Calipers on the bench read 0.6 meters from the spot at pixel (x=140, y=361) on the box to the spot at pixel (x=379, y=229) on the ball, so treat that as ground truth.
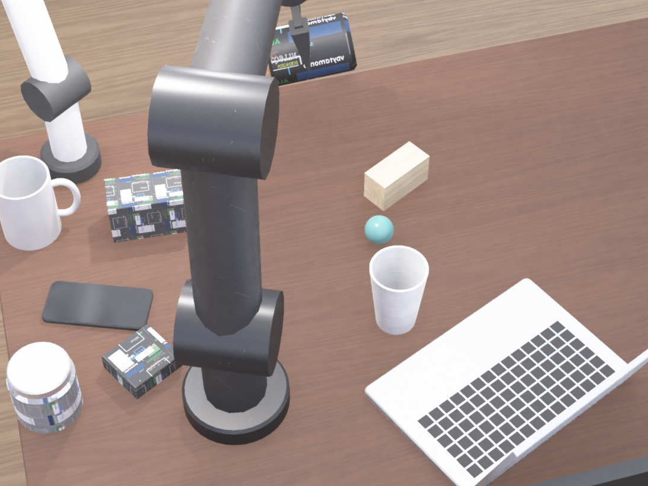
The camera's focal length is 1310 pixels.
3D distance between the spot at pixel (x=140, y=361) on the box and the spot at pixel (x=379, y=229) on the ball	0.6 meters
